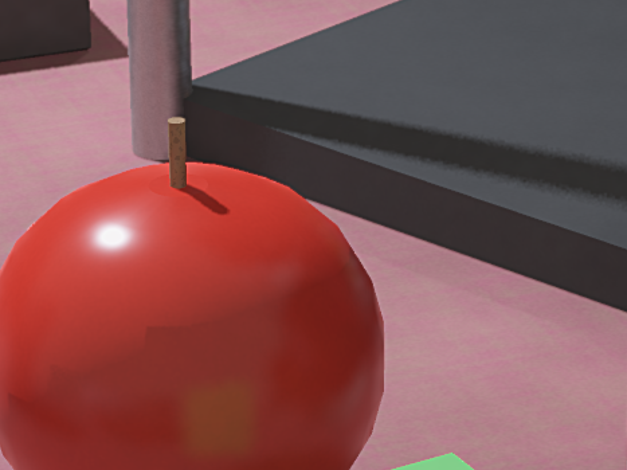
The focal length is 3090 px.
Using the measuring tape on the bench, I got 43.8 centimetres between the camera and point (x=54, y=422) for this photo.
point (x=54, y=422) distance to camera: 43.8 centimetres
